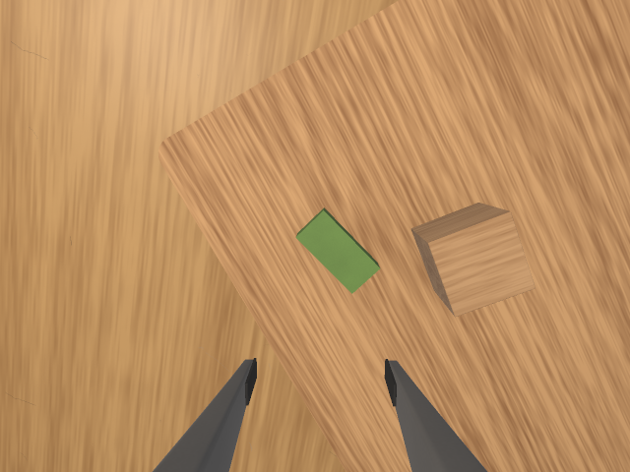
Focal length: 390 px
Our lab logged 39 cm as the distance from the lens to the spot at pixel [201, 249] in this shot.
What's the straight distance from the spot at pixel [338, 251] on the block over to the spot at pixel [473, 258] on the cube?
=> approx. 12 cm
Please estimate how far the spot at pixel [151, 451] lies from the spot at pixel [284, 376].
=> approx. 18 cm
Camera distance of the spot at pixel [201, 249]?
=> 39 cm
